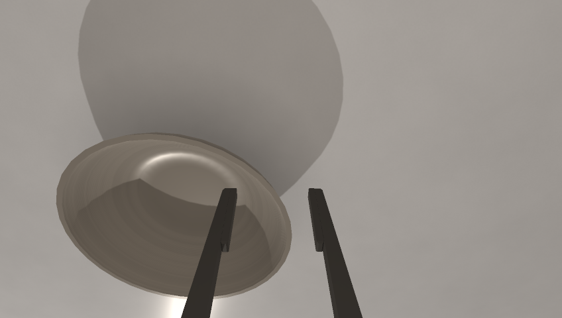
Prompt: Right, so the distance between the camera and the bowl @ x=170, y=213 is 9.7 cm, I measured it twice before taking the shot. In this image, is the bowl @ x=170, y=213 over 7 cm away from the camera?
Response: yep

